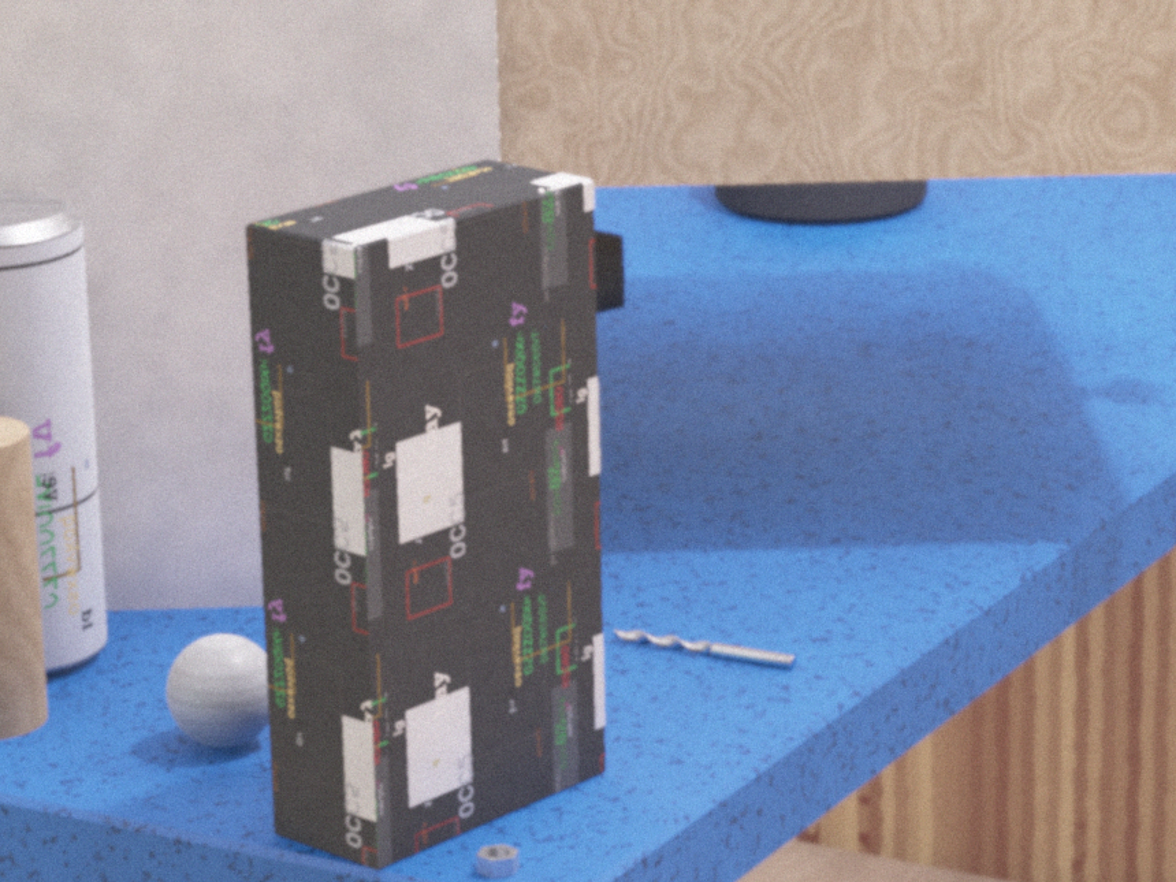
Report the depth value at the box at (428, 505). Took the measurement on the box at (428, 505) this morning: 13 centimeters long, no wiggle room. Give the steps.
True size ≈ 13.0 cm (your figure)
Endpoints: (418, 178), (449, 838)
Size in the image = √((449 - 418)² + (838 - 178)²) = 661 px
Focal length ≈ 4280 px
Distance from the camera = focal length · true size / size in the image = 4280 · 13.0 / 661 = 84.2 cm
